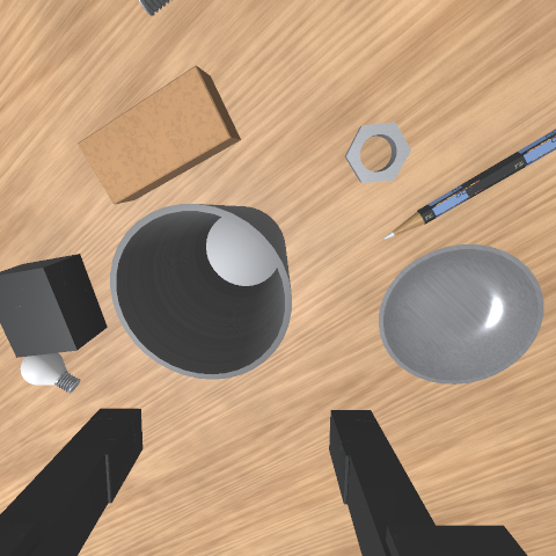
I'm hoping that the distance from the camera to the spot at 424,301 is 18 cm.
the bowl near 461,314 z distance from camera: 24.3 cm
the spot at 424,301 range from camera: 24.3 cm
